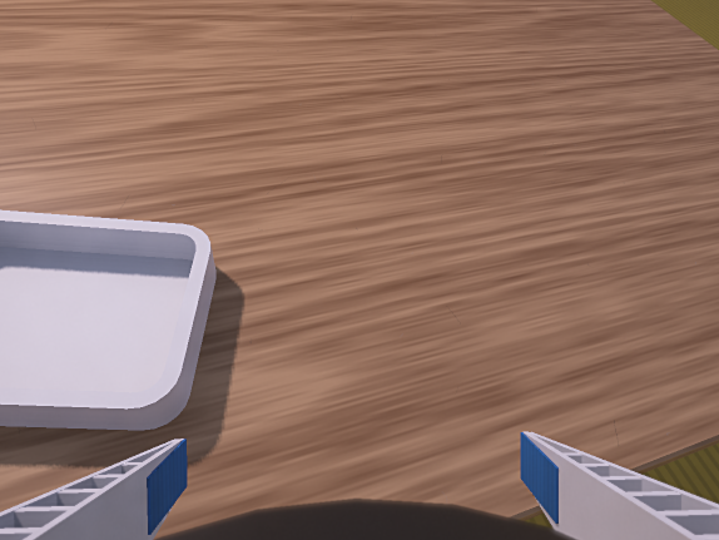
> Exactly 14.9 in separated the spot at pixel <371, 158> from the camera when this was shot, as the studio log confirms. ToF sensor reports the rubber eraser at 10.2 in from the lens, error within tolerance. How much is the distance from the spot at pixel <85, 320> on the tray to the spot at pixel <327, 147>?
8.1 in
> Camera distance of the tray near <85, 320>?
10.4 in
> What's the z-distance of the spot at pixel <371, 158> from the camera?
14.9 in
